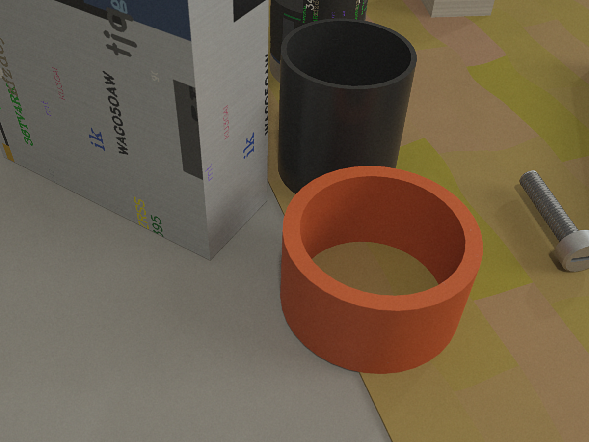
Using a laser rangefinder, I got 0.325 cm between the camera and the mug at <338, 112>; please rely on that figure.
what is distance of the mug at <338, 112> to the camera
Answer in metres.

0.325 cm can't be right. It looks like about 0.325 m.

